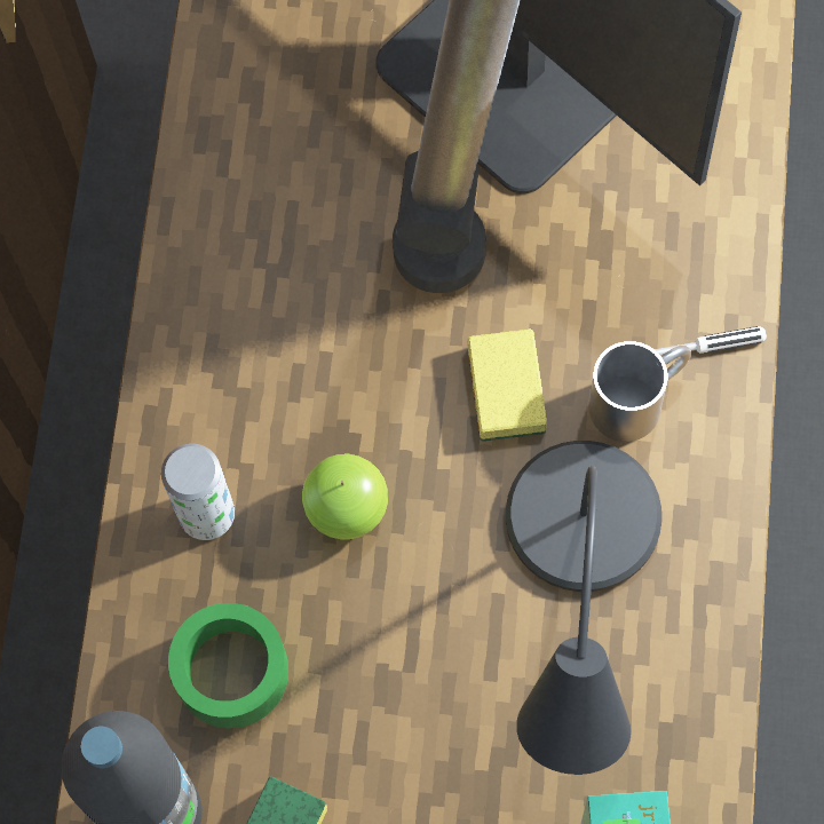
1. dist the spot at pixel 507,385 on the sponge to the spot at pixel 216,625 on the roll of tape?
About 35 centimeters.
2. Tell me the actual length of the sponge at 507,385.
About 10 centimeters.
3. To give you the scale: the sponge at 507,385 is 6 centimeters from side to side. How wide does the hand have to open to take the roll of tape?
About 10 centimeters.
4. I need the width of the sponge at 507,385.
6 centimeters.
